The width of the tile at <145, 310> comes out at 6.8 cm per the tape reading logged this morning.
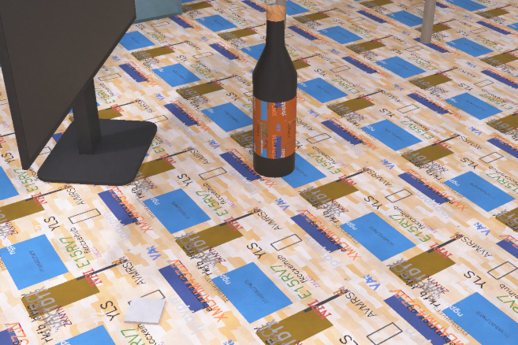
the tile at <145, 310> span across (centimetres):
6.8
